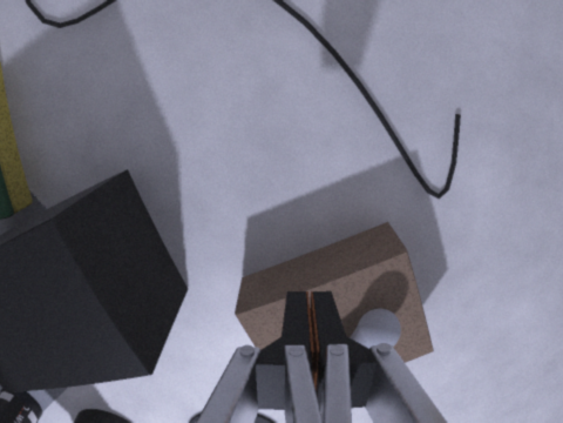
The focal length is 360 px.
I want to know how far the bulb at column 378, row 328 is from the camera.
about 18.1 centimeters

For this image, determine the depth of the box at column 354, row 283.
about 19.5 centimeters

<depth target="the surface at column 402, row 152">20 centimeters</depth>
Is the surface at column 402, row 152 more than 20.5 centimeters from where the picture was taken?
no

